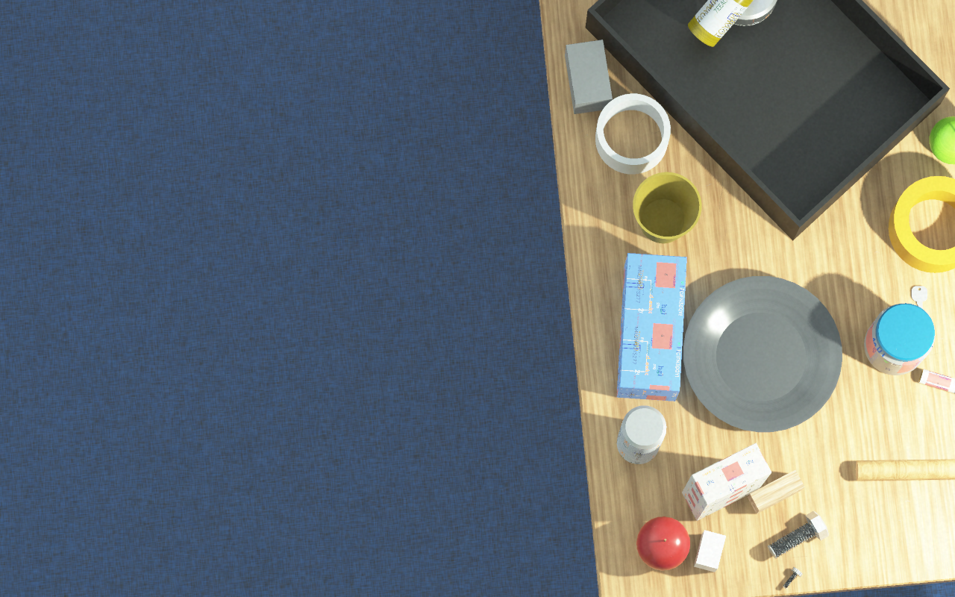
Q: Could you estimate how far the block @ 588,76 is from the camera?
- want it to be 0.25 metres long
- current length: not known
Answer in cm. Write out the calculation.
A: Actual size ~ 8.6 cm
Edges: (583, 43), (593, 110)
Size in pixels = sqrt((593 - 583)**2 + (110 - 43)**2) = 68 px
Focal length ~ 2760 px
Depth = focal length * actual size / size in pixels = 2760 * 8.6 / 68 = 349.1 cm
